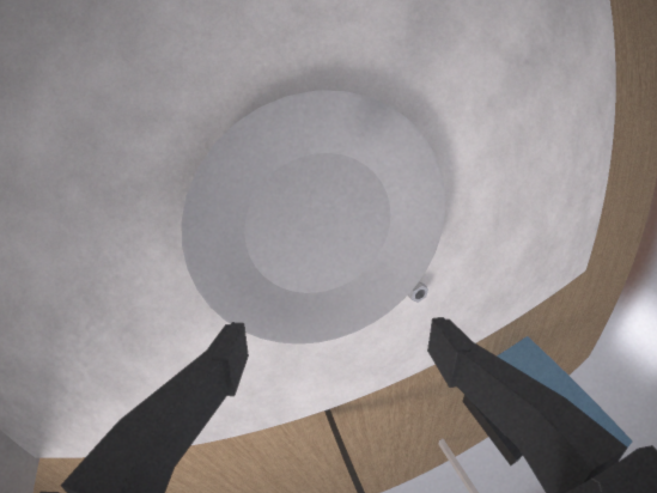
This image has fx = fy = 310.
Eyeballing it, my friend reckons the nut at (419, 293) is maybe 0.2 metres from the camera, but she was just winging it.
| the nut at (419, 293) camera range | 0.322 metres |
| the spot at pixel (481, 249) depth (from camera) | 0.329 metres |
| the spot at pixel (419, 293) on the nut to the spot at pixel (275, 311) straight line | 0.156 metres |
